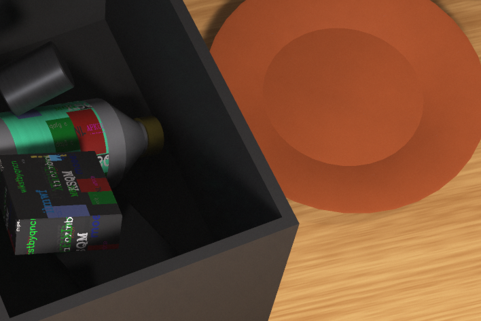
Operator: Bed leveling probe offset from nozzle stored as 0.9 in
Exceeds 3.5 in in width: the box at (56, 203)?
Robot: no
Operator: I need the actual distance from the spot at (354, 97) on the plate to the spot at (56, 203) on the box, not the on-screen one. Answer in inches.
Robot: 12.4 in
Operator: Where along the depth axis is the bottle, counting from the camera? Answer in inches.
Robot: 39.8 in
